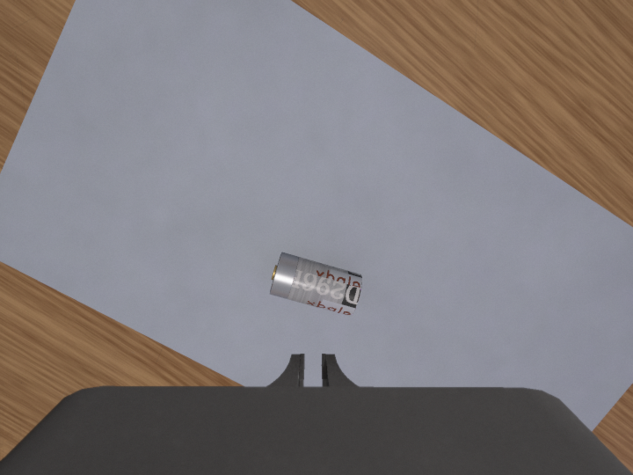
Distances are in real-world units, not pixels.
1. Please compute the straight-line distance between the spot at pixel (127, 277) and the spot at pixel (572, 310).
28.5 cm
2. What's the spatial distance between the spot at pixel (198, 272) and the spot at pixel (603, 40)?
27.1 cm
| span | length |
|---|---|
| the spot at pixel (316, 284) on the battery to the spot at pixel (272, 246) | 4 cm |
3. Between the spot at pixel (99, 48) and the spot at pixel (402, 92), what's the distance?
17 cm
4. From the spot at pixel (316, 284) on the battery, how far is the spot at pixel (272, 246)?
4 cm
